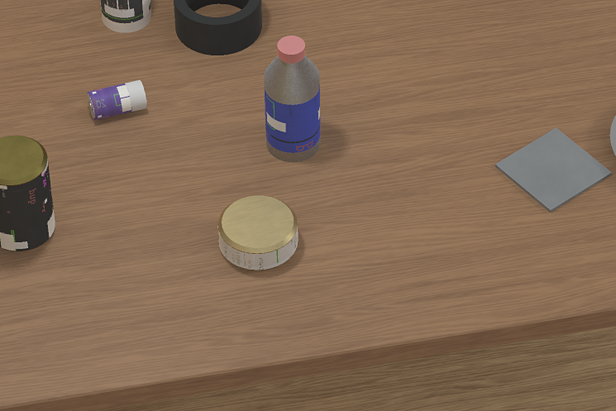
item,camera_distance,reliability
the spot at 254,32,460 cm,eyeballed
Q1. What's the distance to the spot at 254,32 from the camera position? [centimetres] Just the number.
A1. 312

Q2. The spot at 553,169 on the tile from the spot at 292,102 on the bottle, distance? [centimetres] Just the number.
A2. 30

